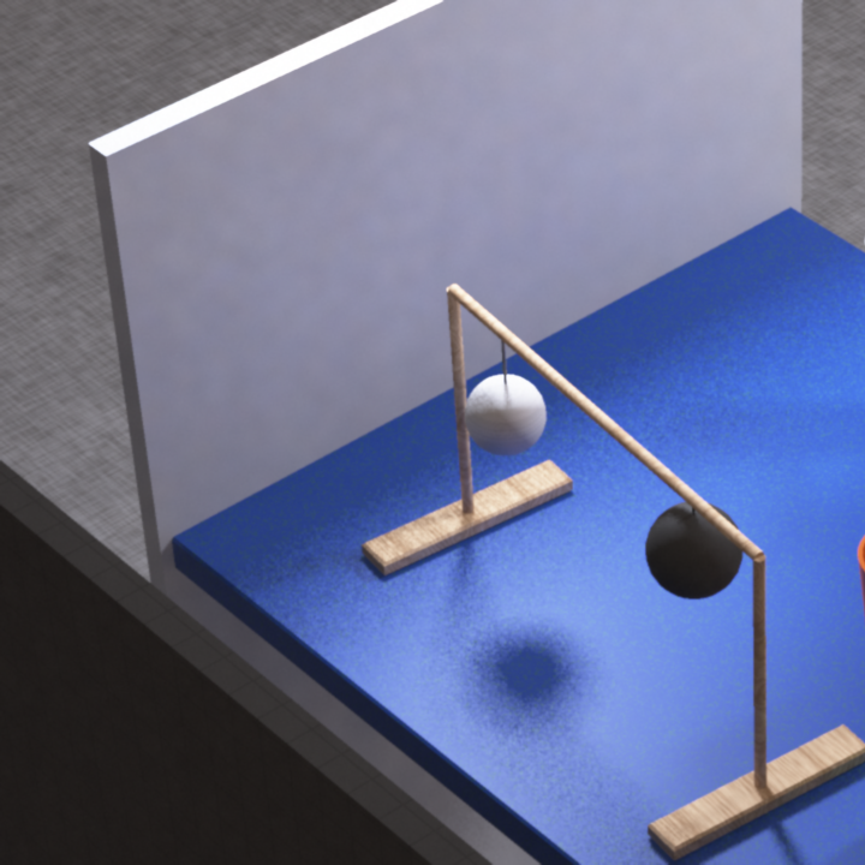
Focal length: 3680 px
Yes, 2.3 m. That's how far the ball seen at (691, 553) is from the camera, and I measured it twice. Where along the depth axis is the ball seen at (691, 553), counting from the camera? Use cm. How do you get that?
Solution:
Depth ≈ 230.0 cm (from the question)
So the depth is 230.0 cm.
